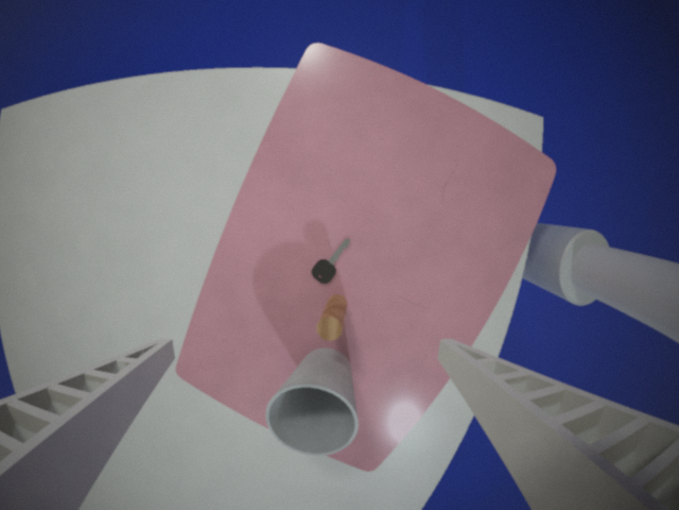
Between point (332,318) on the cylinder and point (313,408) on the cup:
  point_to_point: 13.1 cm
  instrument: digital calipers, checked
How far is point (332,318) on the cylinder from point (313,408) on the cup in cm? It comes to 13.1 cm.
